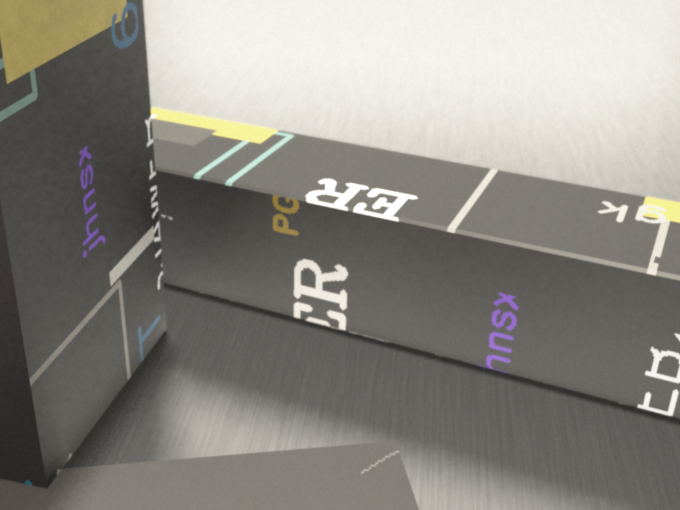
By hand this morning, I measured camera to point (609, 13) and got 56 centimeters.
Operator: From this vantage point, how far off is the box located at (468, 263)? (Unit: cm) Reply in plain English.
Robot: 21.9 centimeters from the camera.
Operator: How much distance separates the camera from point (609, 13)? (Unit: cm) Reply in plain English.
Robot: I'll go with the given 56 centimeters.
